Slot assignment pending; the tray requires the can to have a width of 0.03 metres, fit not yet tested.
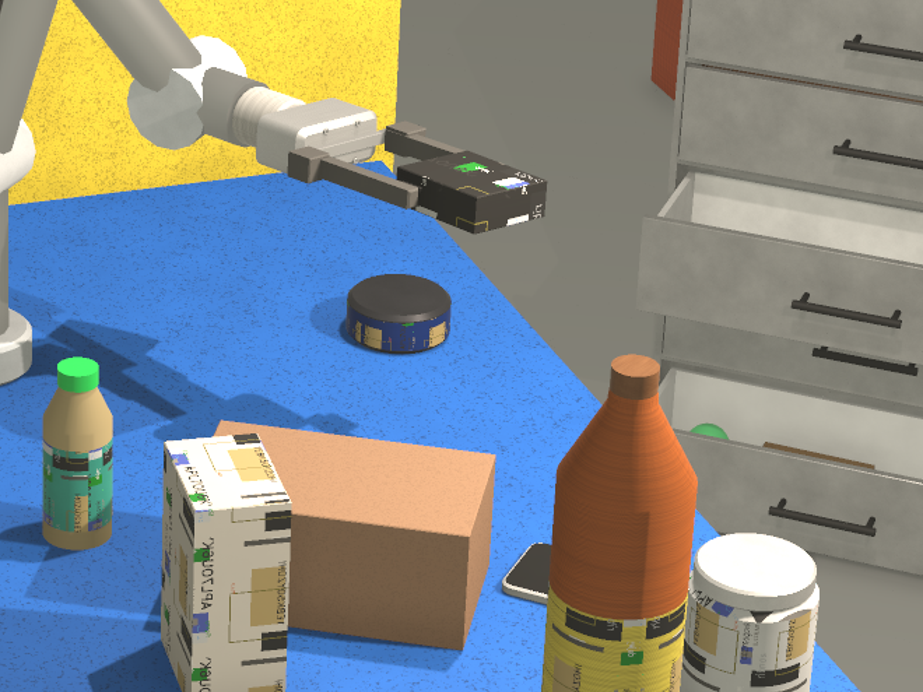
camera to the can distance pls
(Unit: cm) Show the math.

Physical size ≈ 8.2 cm
Edges: (347, 313), (449, 313)
Size in pixels = 449 - 347 = 102 px
Focal length ≈ 3570 px
Distance = focal length * physical size / size in pixels = 3570 * 8.2 / 102 = 287.0 cm
